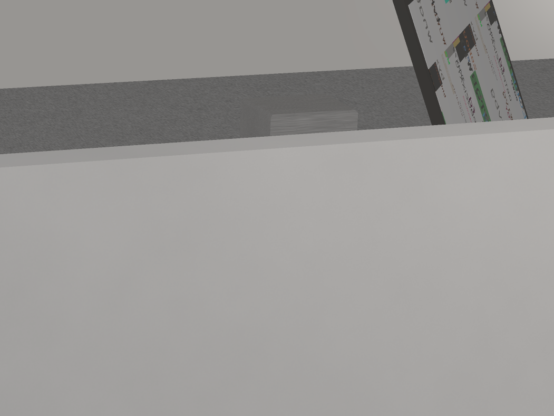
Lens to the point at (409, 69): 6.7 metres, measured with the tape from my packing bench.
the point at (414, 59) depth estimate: 1.6 metres
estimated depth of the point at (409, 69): 6.7 metres
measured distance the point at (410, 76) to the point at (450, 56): 4.9 metres
